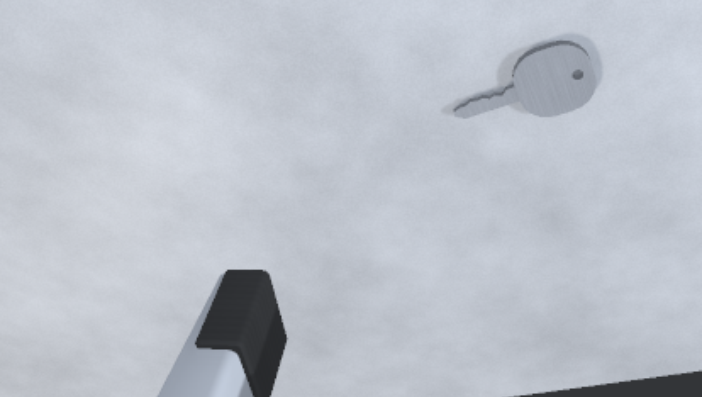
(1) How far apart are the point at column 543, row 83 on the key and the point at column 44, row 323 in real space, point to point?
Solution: Approx. 272 mm.
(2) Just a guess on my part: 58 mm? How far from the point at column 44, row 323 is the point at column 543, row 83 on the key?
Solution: Approx. 272 mm.
